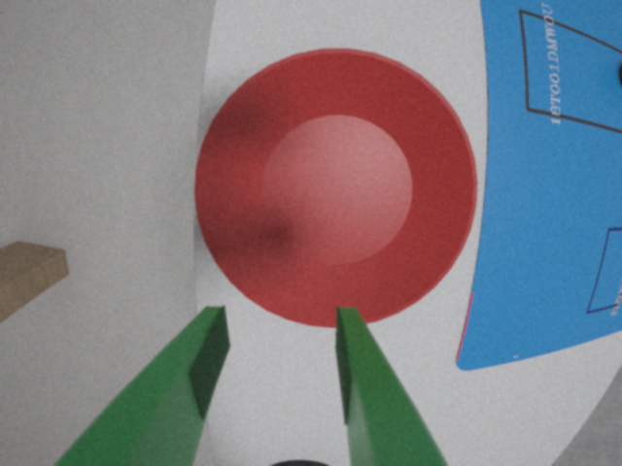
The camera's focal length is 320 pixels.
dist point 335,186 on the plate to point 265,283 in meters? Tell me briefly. Straight-line distance, point 335,186 on the plate to point 265,283: 0.074 meters.
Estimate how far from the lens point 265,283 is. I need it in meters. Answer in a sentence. The range from the camera to point 265,283 is 0.197 meters.
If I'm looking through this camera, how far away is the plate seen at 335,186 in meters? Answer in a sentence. The plate seen at 335,186 is at a depth of 0.194 meters.
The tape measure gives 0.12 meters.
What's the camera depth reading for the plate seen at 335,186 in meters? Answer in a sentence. The range from the camera to the plate seen at 335,186 is 0.12 meters.
